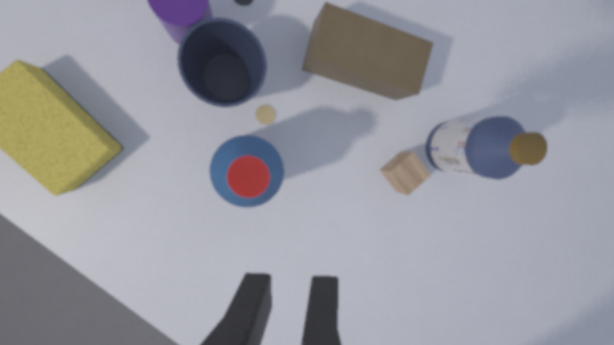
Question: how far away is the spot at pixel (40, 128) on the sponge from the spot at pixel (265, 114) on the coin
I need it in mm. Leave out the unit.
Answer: 206

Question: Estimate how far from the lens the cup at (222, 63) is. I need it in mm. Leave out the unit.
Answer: 407

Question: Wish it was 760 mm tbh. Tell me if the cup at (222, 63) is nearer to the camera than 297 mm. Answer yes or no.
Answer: No

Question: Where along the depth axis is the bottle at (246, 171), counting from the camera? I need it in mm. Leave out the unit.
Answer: 268

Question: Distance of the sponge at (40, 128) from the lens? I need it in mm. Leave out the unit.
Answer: 351

